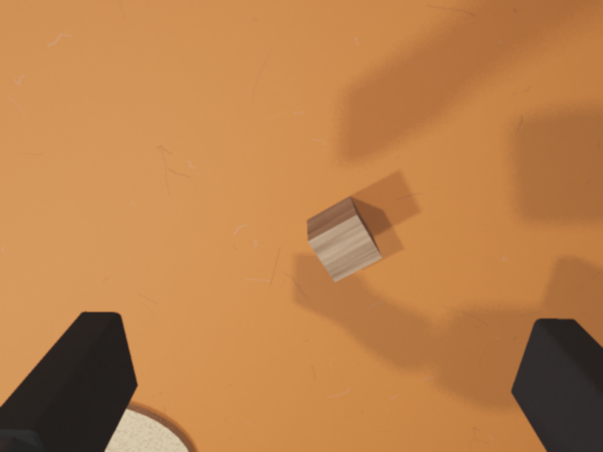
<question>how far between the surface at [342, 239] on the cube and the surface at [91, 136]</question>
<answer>11 centimetres.</answer>
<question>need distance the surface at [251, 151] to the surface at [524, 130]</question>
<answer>11 centimetres.</answer>
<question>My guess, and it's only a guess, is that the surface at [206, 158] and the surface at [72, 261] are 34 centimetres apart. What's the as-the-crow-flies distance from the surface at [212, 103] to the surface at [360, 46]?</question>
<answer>6 centimetres.</answer>
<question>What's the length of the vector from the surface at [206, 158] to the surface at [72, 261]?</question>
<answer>8 centimetres.</answer>
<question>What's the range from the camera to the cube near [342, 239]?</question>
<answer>15 centimetres.</answer>
